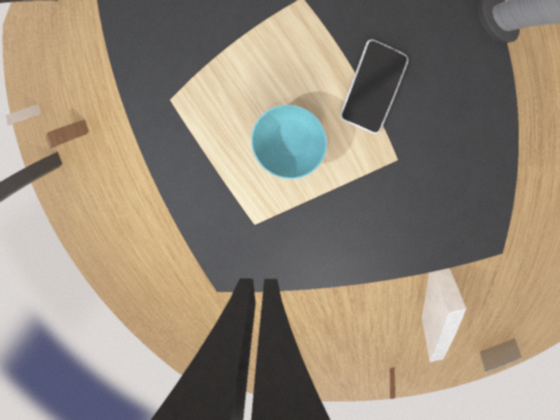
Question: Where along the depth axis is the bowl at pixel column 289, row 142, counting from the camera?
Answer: Roughly 36.8 cm.

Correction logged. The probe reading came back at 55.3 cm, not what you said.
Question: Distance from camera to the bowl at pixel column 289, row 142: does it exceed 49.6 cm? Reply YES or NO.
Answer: YES

